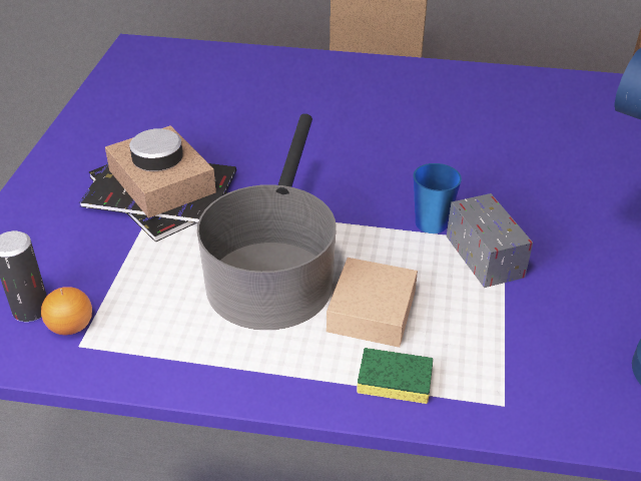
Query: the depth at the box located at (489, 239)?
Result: It's roughly 1.211 meters from the lens.
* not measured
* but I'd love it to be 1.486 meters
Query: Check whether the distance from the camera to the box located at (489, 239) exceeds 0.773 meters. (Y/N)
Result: Y
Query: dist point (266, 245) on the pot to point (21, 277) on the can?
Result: About 0.378 meters.
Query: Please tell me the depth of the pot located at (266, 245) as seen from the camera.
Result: About 1.303 meters.
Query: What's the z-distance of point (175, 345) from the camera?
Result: Roughly 1.142 meters.
